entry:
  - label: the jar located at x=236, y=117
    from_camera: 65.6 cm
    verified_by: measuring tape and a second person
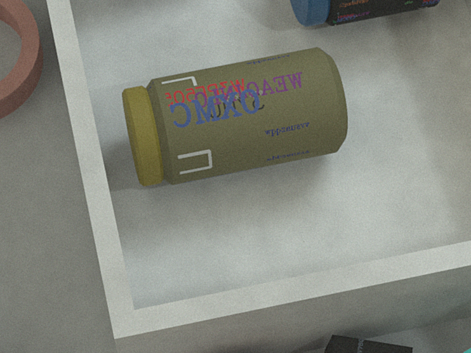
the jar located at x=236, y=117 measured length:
13.5 cm
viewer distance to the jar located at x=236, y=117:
65.6 cm
